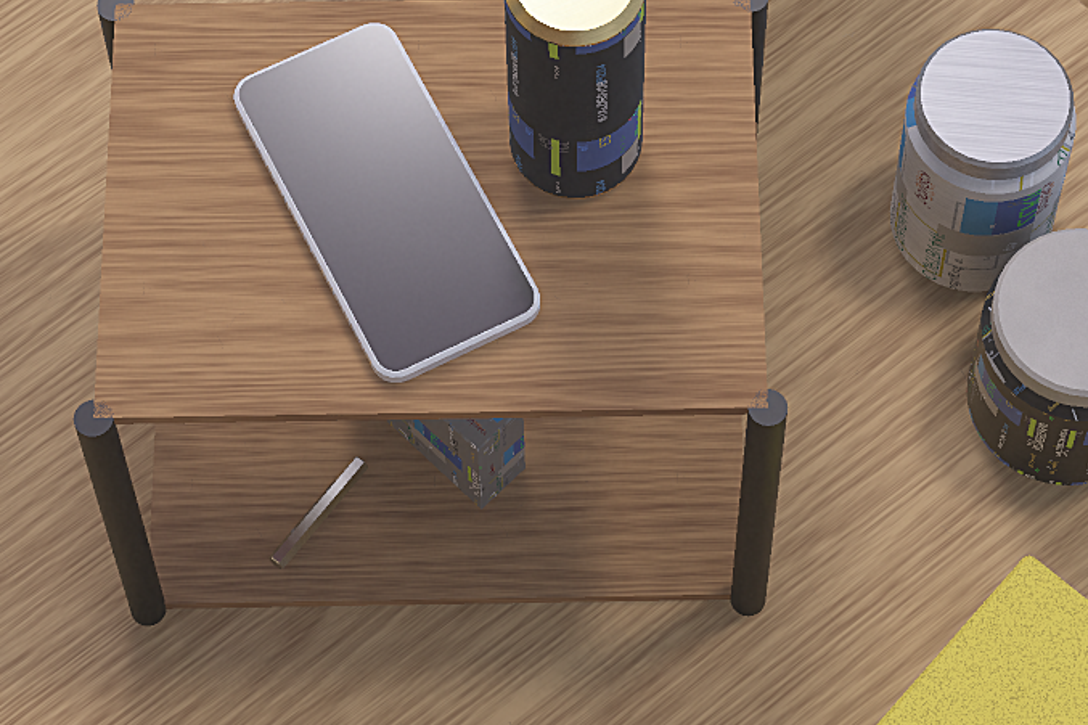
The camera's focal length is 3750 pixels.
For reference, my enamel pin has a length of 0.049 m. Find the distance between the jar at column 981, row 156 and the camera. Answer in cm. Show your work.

Real size: about 7.1 cm
Edge pixels: (901, 146), (1064, 173)
Size in pixels = sqrt((1064 - 901)^2 + (173 - 146)^2) = 165 px
Distance = focal length * real size / size in pixels = 3750 * 7.1 / 165 = 161.4 cm
